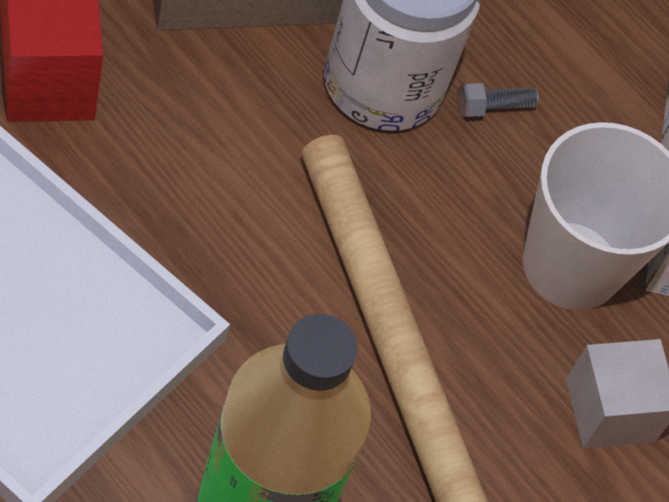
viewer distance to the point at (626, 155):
43.7 in
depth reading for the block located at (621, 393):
42.1 in
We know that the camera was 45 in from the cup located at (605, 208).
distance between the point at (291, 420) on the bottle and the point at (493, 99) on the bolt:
14 in
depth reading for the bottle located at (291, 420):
34.7 in
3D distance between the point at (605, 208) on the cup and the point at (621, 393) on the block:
4.9 in
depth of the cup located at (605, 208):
45 in
